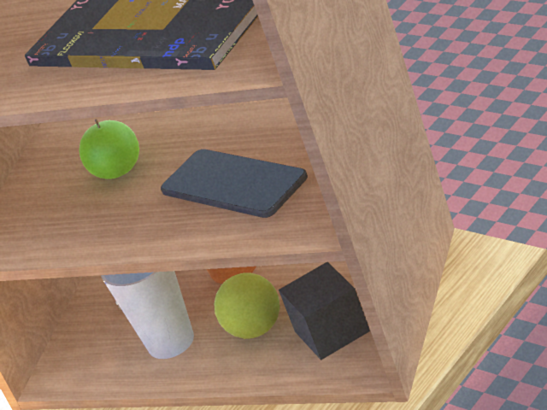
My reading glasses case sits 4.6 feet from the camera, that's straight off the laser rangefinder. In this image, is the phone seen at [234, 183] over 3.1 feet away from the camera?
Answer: Yep
